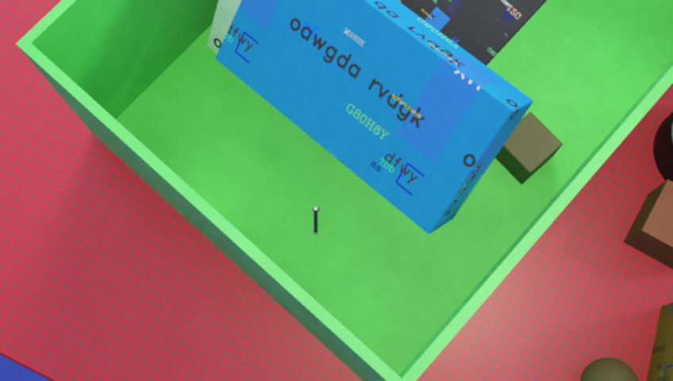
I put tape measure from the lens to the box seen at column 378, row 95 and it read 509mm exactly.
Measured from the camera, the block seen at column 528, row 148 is 633mm away.
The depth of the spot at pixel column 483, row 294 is 478mm.
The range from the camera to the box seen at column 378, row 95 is 509mm.
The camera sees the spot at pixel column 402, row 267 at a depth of 645mm.
